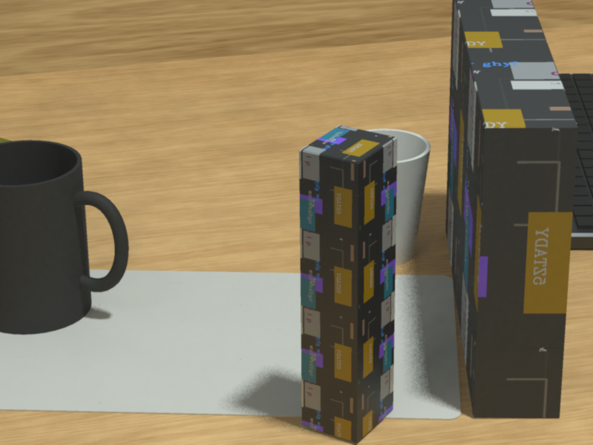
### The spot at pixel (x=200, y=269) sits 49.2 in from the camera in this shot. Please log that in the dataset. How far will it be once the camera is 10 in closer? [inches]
39.2 in

